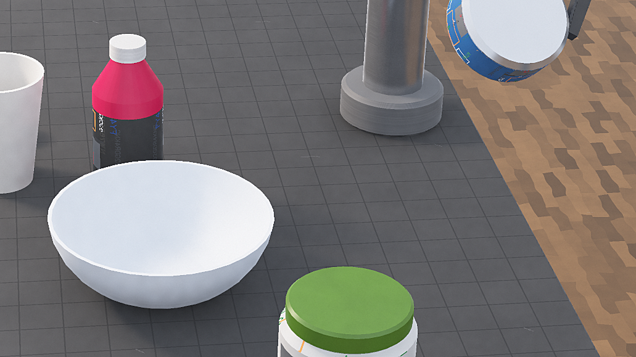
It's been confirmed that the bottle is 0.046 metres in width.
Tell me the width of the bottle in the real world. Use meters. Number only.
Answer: 0.046
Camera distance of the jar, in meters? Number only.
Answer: 0.849
